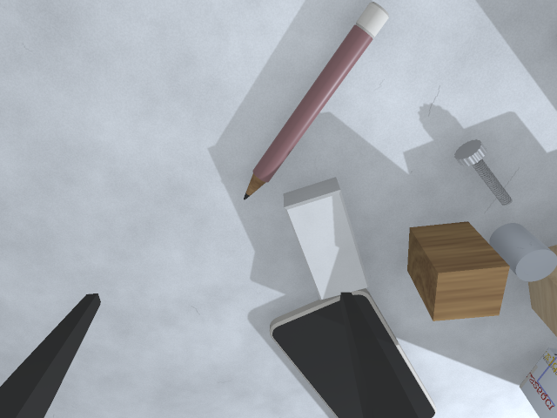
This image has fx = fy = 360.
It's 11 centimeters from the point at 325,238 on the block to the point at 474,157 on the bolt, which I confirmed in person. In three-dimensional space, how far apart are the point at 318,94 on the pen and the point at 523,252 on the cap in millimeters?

179

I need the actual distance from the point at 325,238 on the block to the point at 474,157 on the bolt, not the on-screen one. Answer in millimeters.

110

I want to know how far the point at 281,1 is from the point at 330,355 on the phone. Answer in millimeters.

287

